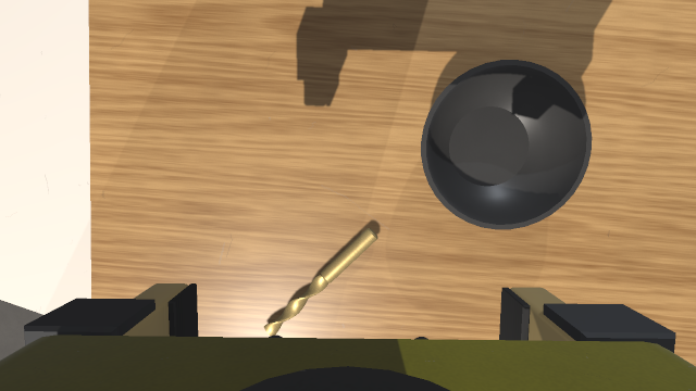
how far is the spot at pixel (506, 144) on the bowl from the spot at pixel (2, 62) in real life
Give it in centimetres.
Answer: ~33.5cm.
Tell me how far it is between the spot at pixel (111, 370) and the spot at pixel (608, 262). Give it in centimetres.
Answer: ~29.1cm.
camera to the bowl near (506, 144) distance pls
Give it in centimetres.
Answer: ~25.2cm.
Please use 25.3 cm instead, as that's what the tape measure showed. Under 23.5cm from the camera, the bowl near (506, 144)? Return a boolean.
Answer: False
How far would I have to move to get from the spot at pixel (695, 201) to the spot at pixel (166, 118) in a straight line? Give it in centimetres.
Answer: ~35.4cm.
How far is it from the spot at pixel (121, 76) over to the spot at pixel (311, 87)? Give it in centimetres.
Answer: ~12.6cm.
